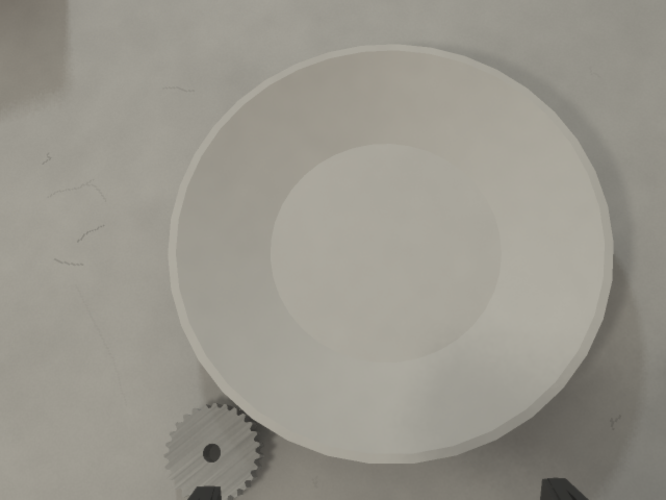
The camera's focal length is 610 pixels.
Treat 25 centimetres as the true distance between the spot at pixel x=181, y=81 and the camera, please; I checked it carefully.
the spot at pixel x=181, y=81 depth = 25 centimetres
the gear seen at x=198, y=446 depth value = 19.6 centimetres
